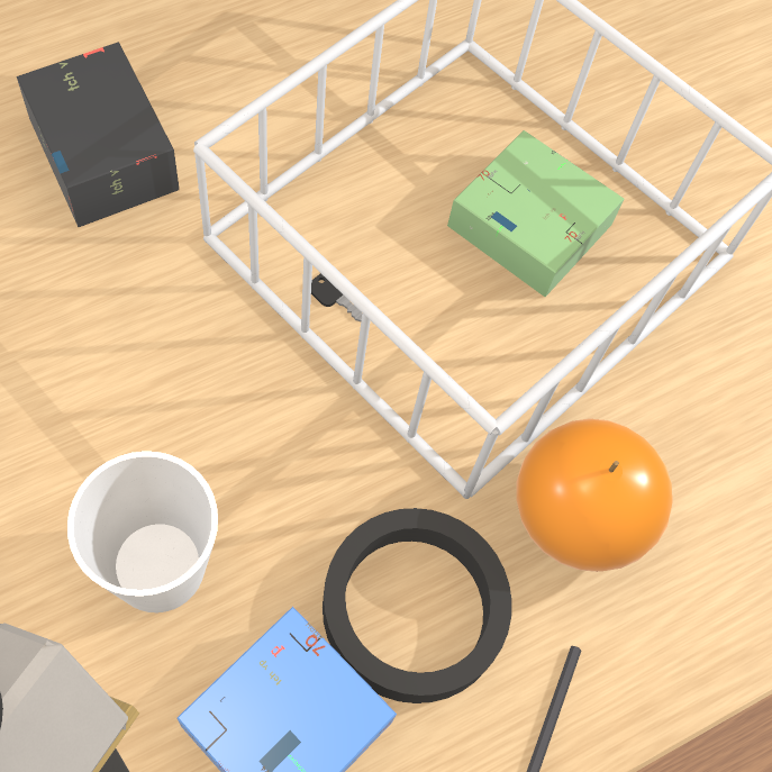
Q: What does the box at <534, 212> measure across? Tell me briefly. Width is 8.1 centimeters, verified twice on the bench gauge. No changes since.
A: 8.1 centimeters wide.
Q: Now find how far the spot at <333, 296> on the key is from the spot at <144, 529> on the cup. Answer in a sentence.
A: I get 18.3 centimeters.
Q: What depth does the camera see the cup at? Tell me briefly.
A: 63 centimeters.
